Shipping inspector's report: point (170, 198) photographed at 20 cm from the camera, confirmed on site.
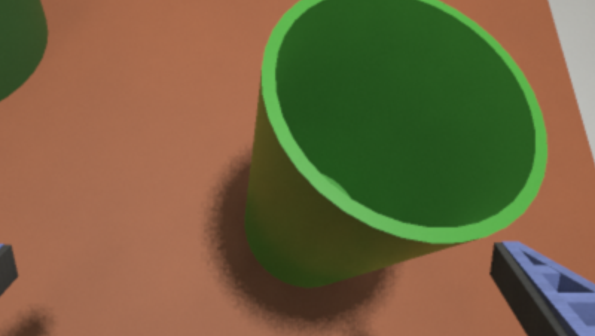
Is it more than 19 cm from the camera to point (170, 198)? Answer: yes
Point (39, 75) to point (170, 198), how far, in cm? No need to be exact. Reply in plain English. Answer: 8 cm
